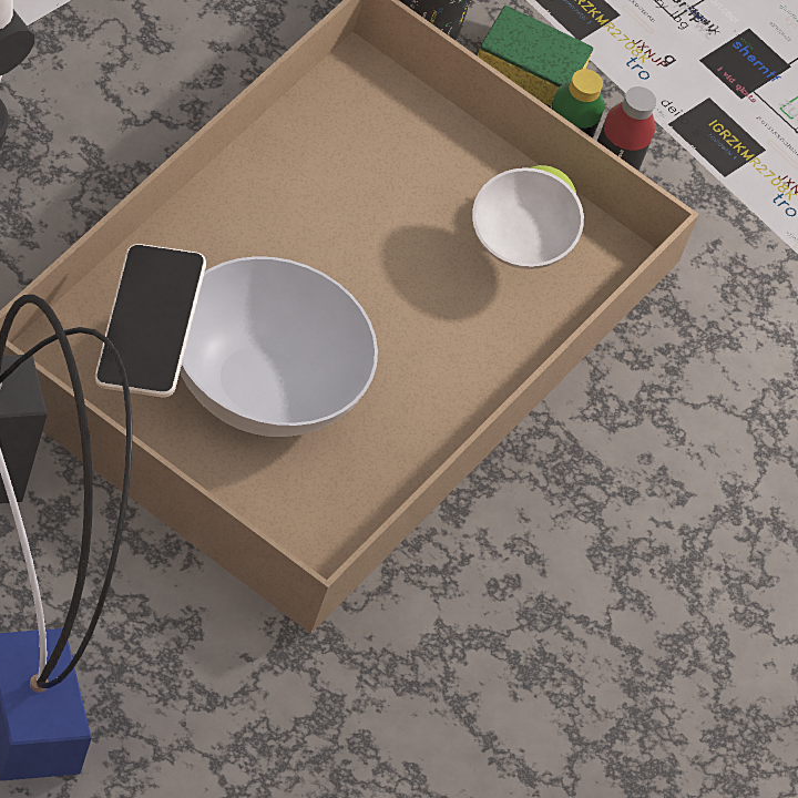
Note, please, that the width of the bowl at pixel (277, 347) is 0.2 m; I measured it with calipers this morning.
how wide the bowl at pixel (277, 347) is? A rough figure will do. 0.2 m
